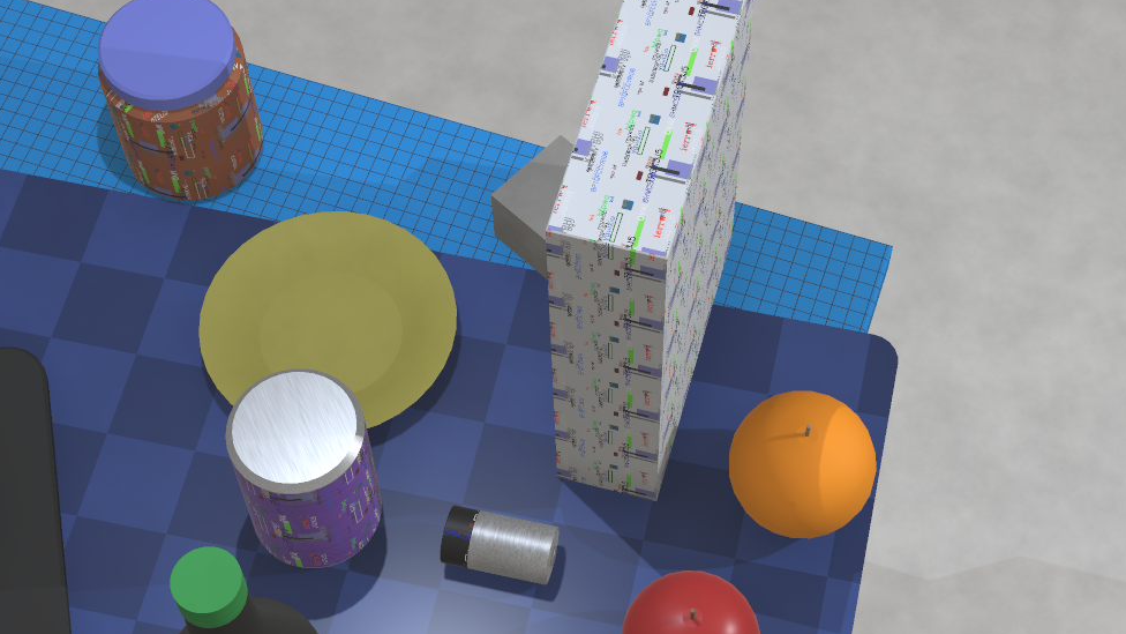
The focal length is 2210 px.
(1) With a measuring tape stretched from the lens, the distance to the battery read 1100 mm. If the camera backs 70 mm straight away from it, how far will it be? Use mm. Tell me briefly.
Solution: It works out to 1170 mm.
